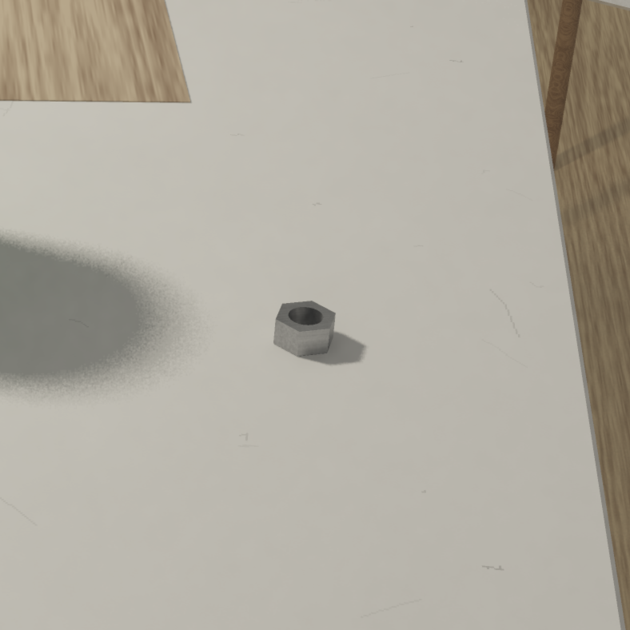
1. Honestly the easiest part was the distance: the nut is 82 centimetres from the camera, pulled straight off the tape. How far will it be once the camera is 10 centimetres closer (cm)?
72 centimetres
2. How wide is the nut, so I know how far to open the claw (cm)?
About 2.3 centimetres
